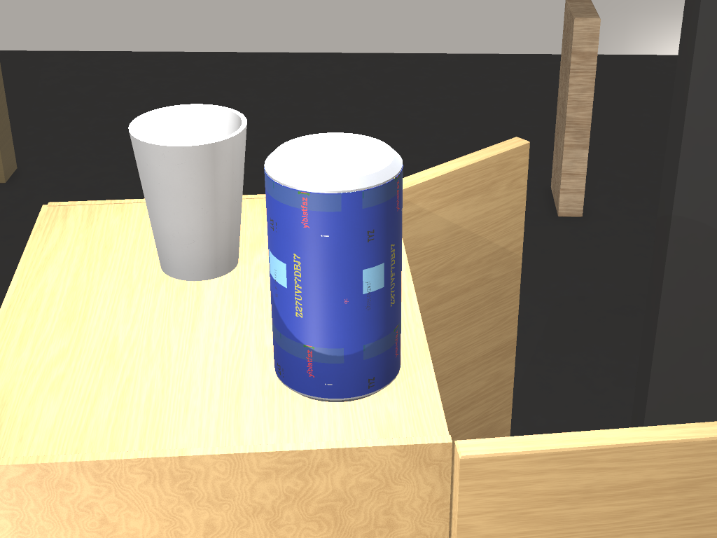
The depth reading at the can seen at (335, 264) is 53.1 cm.
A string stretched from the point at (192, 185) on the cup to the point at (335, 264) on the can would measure 15.1 cm.
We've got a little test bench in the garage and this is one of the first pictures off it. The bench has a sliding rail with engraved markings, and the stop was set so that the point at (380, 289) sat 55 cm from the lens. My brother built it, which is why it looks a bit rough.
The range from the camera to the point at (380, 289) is 55 cm.
